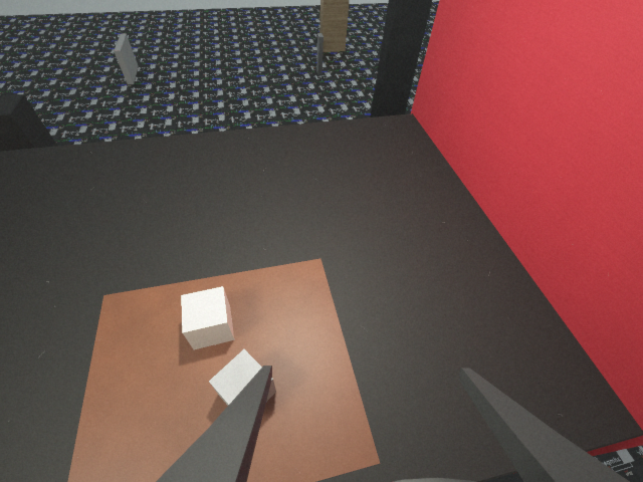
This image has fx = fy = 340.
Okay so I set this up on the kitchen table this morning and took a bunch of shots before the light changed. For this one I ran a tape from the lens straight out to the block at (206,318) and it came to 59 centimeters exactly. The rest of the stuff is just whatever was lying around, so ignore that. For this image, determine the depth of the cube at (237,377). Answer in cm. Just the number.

53.3

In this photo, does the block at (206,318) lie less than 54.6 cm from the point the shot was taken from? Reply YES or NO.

NO

